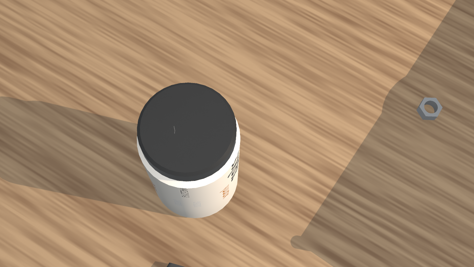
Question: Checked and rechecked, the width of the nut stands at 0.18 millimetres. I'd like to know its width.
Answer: That 0.18 millimetres doesn't fit this picture. I'd estimate 17 millimetres.

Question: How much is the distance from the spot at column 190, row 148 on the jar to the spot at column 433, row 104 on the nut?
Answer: ~232 millimetres

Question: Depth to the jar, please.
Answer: ~359 millimetres

